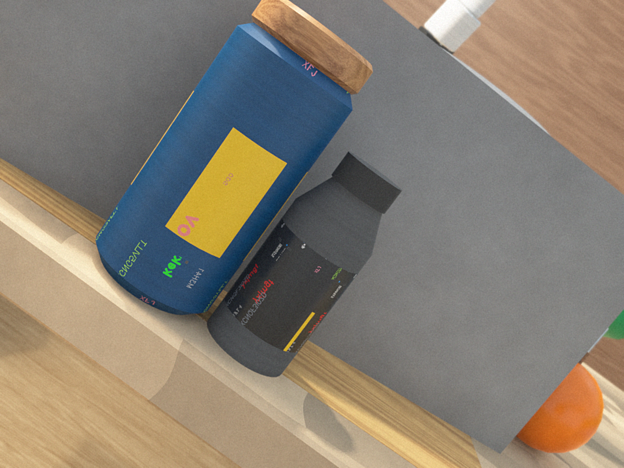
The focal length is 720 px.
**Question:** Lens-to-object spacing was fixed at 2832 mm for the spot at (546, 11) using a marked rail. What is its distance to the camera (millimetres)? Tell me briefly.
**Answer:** No need to estimate: it's 2832 mm.

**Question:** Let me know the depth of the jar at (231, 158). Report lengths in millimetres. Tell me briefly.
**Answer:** The camera is 292 mm from the jar at (231, 158).

